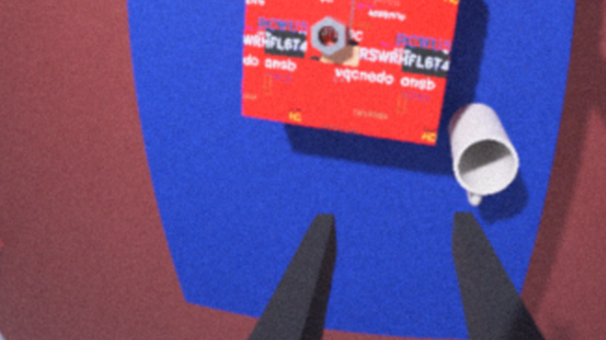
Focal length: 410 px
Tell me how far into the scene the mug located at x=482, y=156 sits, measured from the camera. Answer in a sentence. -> The z-distance from the camera to the mug located at x=482, y=156 is 0.464 m.
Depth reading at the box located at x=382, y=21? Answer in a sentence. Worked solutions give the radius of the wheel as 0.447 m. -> The camera sees the box located at x=382, y=21 at a depth of 0.362 m.
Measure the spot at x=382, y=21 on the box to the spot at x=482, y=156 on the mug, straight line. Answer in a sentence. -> From the spot at x=382, y=21 on the box to the spot at x=482, y=156 on the mug it is 0.218 m.
